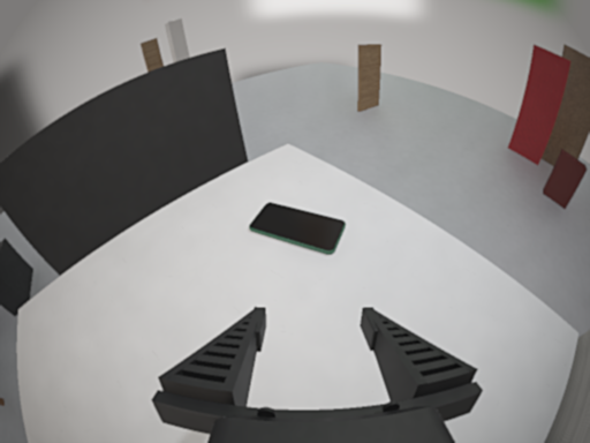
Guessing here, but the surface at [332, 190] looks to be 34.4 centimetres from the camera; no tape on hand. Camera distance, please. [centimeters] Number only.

44.5

